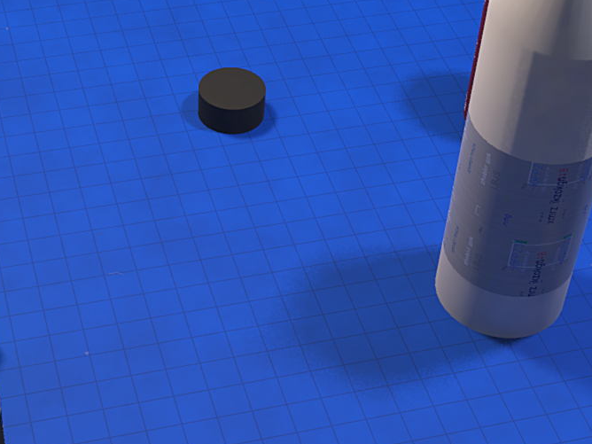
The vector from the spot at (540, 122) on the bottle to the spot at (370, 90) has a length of 322mm.
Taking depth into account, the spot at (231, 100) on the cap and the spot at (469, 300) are 254mm apart.
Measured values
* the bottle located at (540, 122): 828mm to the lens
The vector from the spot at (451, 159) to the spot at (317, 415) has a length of 271mm.
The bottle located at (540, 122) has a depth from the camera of 828mm.
